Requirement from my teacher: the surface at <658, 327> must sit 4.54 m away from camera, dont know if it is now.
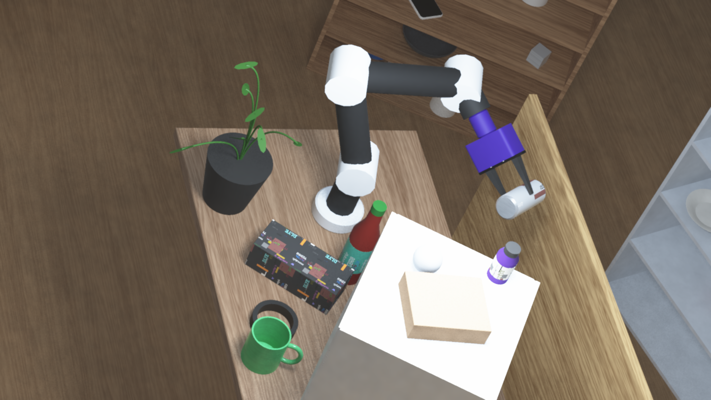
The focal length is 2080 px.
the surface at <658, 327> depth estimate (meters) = 5.76
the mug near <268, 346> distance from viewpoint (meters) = 4.2
